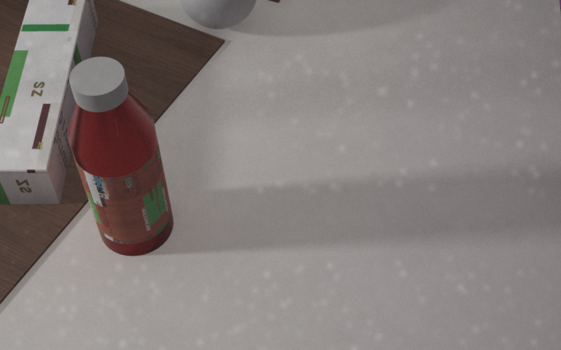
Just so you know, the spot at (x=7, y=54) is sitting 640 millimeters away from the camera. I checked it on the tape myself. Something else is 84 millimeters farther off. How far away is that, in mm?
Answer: 724
